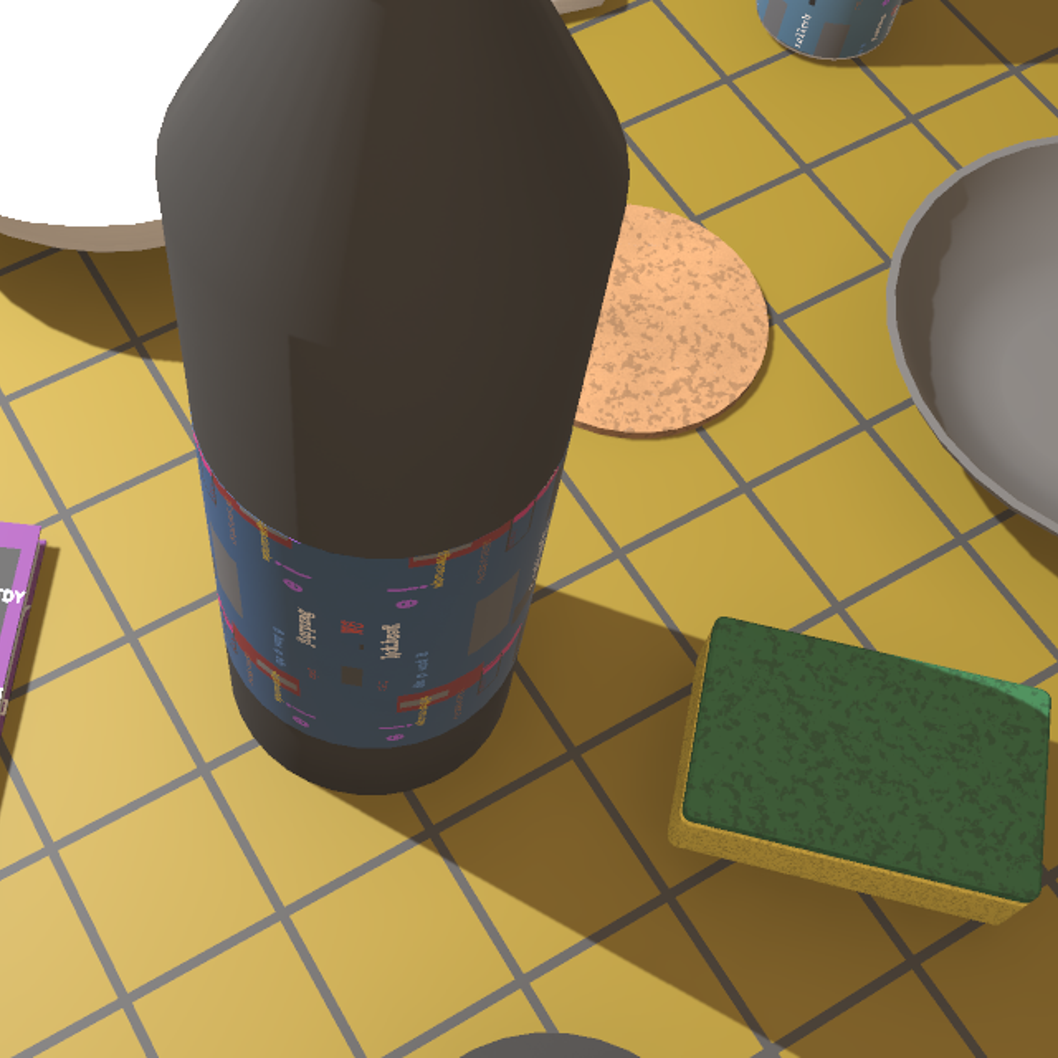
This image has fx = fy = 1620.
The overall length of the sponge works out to 10 cm.
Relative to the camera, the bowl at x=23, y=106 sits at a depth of 61 cm.
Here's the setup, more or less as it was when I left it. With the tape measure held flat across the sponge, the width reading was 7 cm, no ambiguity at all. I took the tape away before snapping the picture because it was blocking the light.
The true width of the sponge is 7 cm.
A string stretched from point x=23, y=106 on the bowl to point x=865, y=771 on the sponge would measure 39 cm.
